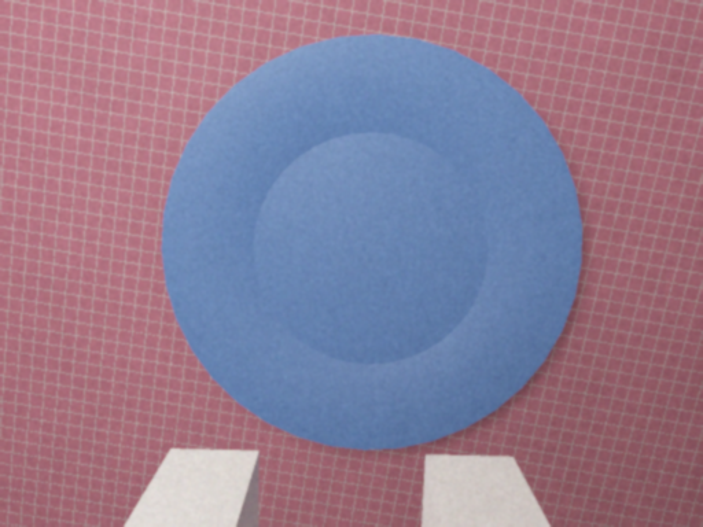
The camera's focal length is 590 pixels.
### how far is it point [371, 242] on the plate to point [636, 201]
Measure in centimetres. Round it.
16 cm

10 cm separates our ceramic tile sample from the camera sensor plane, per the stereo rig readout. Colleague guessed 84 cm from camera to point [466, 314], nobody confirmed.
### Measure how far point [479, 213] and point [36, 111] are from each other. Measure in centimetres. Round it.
27 cm

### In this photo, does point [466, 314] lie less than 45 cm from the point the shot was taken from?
yes

